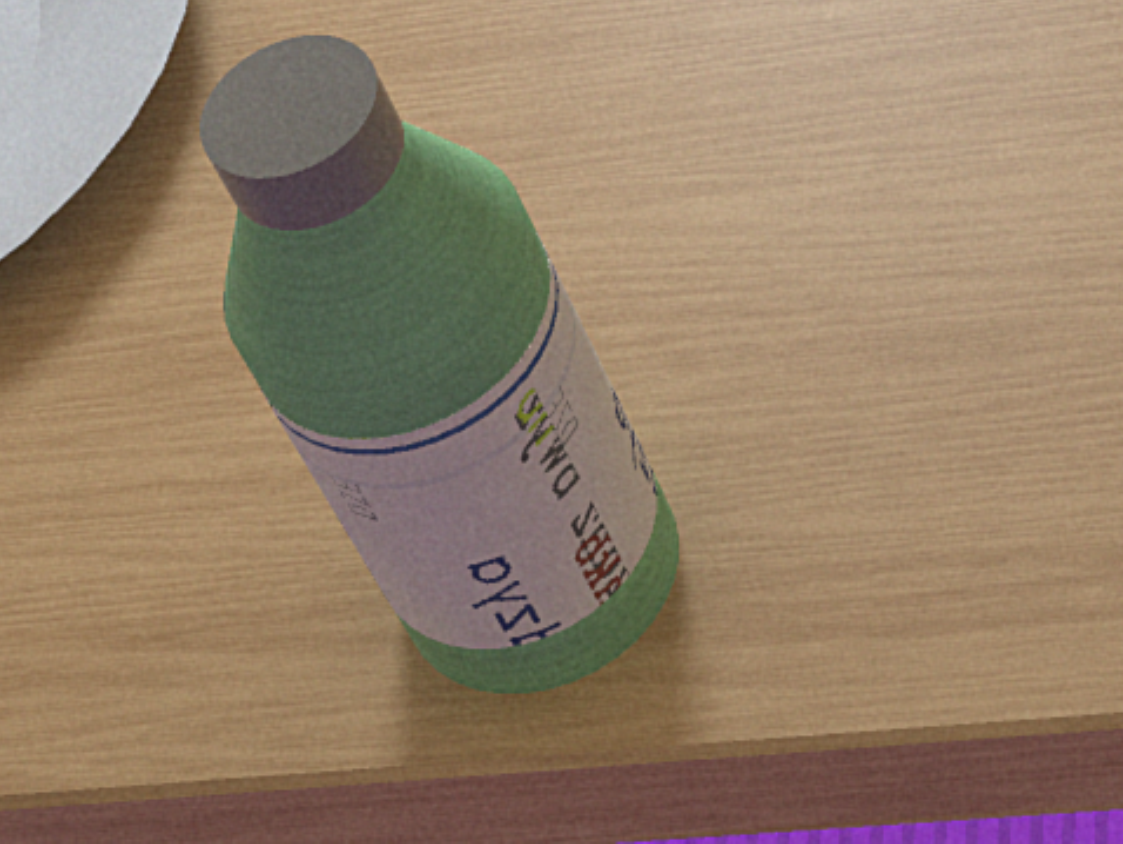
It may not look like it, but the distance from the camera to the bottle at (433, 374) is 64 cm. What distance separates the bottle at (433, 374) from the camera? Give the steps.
Distance from the camera: about 64.0 cm (given)
Answer: 64.0 cm
